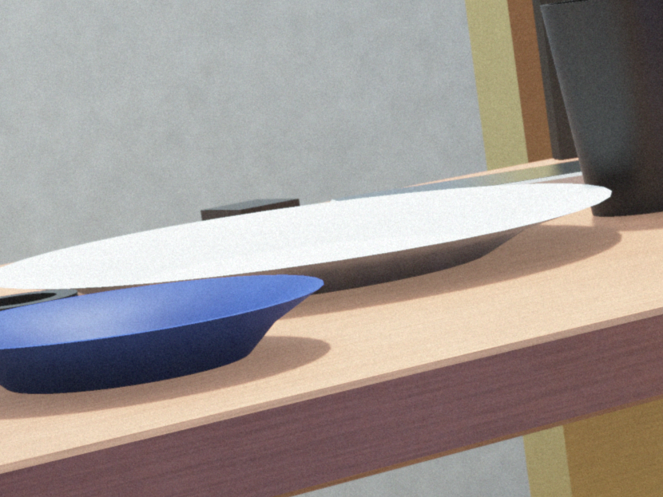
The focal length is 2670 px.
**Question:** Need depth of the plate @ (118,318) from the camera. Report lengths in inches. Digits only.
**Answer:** 37.8

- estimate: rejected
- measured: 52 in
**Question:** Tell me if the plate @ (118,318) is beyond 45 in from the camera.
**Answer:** Yes

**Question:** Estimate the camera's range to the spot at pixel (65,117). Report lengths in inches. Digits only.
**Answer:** 250.5

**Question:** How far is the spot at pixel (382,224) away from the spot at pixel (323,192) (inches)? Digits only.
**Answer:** 203.5

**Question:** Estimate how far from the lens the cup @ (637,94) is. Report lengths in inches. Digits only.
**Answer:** 63.3

